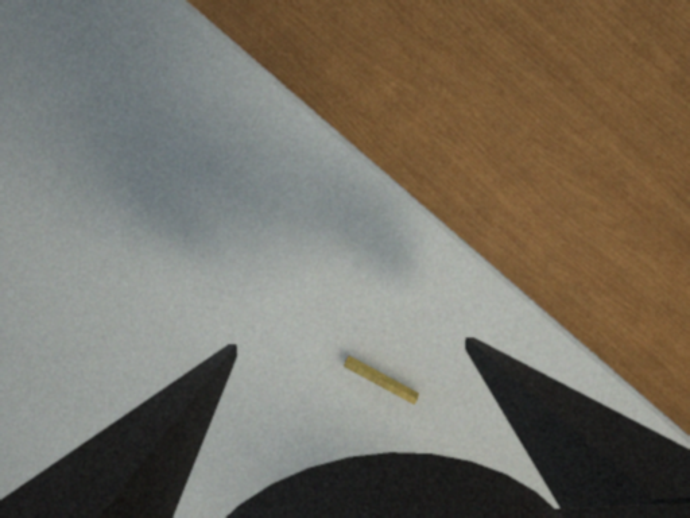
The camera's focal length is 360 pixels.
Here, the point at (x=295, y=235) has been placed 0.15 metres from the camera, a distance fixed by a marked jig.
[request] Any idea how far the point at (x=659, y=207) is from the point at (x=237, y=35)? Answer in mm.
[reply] 826 mm
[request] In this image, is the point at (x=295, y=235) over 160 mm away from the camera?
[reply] No
